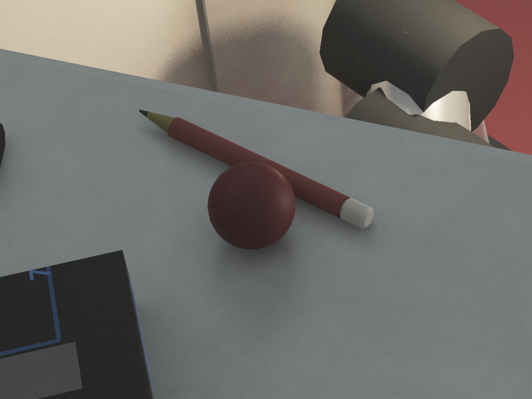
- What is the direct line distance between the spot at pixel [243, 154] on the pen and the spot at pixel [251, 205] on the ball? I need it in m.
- ~0.042 meters
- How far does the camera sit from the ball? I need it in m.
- ~0.415 meters
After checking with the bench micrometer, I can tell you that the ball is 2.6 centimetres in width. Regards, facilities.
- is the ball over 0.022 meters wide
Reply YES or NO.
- YES
